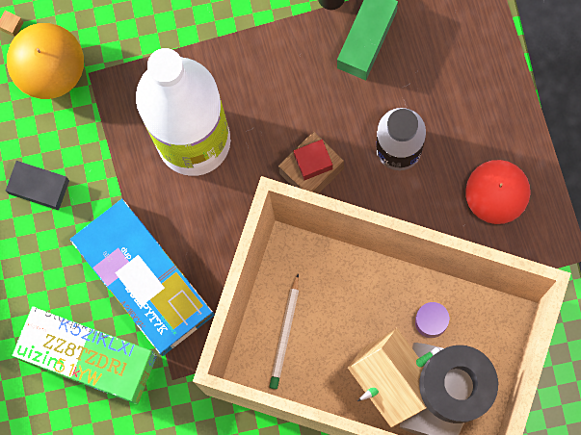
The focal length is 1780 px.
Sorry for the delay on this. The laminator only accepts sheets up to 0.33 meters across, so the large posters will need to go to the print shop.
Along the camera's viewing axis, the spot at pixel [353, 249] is 1.81 meters out.
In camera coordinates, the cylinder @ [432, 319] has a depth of 1.77 meters.
